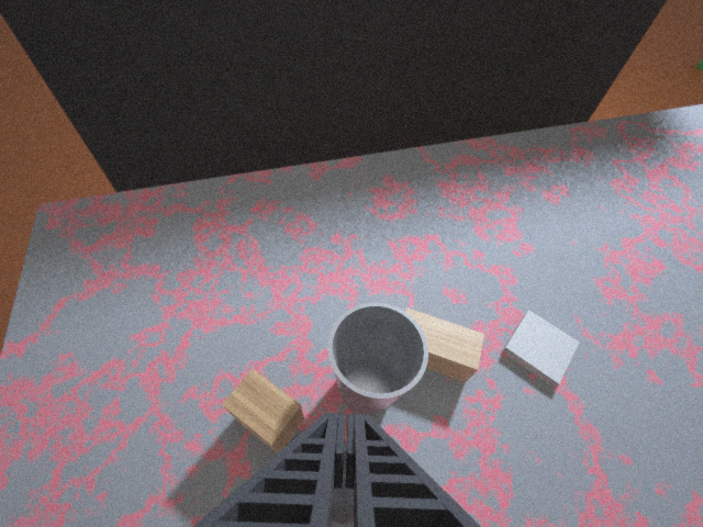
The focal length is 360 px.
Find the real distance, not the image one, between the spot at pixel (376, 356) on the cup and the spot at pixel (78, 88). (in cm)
56.8

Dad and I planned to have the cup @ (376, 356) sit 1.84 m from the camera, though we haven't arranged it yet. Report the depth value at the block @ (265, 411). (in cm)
25.3

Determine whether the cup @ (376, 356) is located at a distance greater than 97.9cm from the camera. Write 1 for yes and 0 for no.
0

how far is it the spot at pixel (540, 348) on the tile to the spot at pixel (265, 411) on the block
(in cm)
24.6

